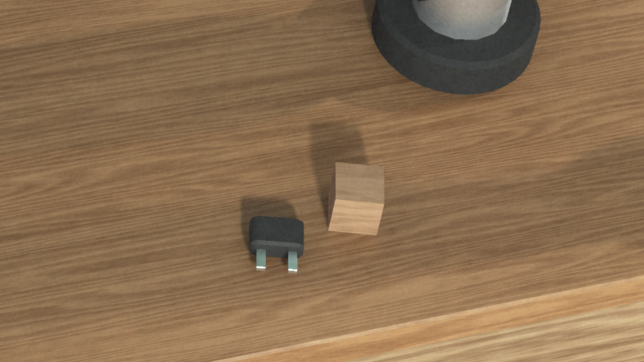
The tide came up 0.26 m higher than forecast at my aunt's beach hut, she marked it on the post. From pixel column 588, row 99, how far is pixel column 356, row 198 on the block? The distance is about 0.23 m.
